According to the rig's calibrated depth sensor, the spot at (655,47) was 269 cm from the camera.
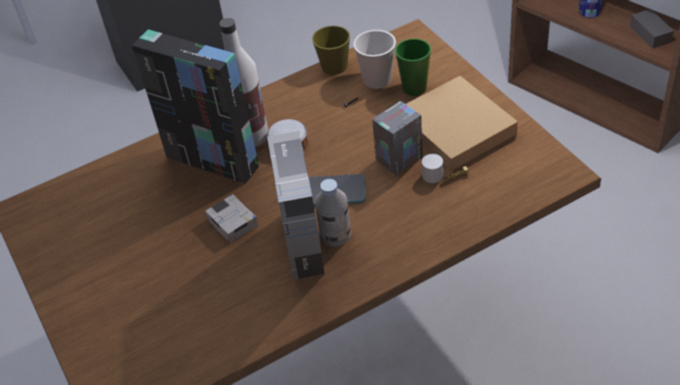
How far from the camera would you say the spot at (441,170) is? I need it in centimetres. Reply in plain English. Depth: 191 cm.
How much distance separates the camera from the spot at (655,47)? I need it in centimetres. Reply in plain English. 269 cm from the camera.
